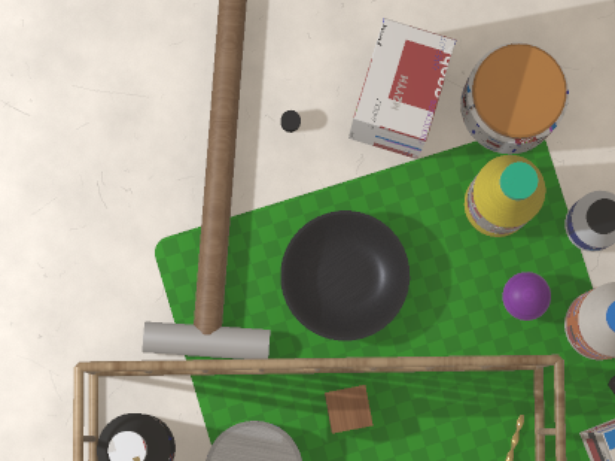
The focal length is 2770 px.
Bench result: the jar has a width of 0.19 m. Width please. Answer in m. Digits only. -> 0.19
